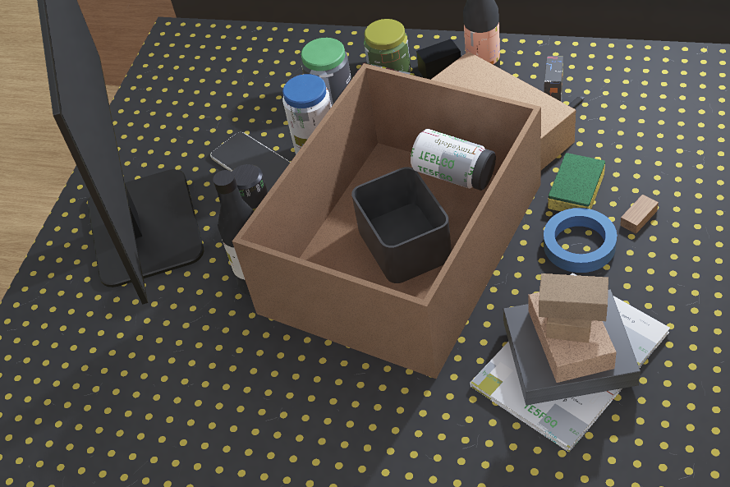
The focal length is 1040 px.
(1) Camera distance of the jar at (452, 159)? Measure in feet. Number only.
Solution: 5.1
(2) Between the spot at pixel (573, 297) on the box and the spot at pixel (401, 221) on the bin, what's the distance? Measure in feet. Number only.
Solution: 1.3
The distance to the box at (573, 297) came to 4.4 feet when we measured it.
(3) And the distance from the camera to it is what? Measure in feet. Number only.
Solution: 4.4
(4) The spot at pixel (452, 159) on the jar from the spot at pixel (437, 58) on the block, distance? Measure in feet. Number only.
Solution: 1.2
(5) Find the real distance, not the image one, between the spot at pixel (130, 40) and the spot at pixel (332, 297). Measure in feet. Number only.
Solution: 5.6
